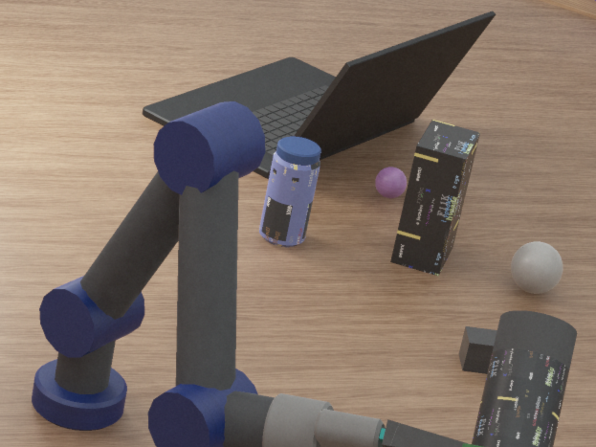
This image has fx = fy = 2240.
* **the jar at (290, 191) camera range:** 2.84 m
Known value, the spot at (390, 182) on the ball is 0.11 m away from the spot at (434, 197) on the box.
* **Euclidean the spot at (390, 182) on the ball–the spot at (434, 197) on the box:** 0.11 m
